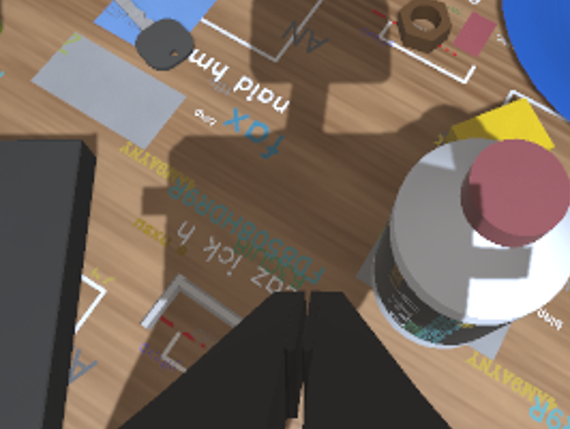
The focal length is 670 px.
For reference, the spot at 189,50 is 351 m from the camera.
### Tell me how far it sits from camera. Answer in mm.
That 351 m doesn't fit this picture. I'd estimate 351 mm.

